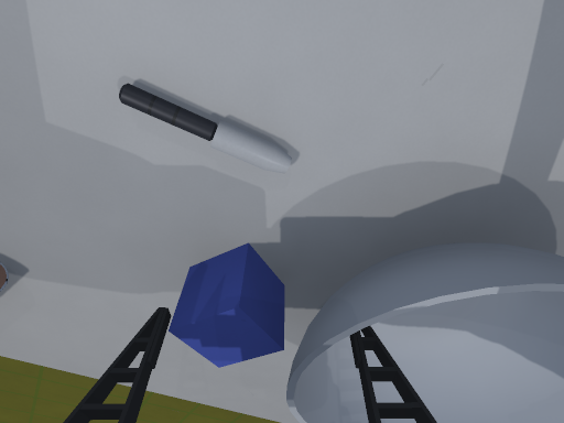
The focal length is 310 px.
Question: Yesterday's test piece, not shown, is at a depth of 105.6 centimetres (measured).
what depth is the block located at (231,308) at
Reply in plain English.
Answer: 11.3 centimetres.

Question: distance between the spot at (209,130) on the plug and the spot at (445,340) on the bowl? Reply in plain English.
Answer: The distance is about 17 centimetres.

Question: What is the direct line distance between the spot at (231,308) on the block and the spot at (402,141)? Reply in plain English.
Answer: Estimated: 8.5 centimetres.

